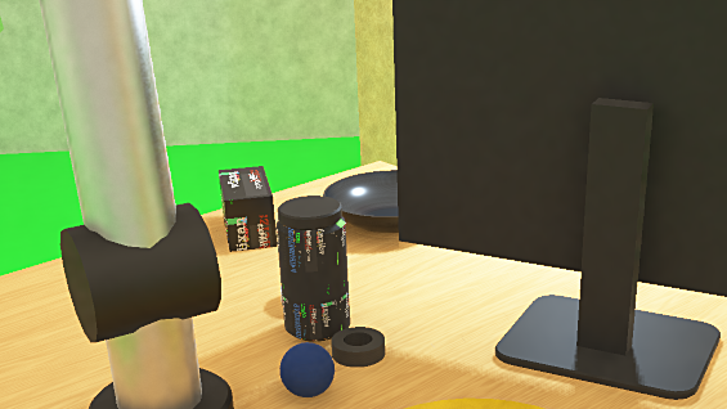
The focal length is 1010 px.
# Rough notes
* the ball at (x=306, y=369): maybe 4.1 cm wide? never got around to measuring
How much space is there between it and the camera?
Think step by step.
Physical span ≈ 5.5 cm
Edge pixels: (279, 369), (333, 369)
Apparent span = 333 - 279 = 54 px
Depth = focal length · physical span / apparent span = 1010 · 5.5 / 54 = 102.9 cm
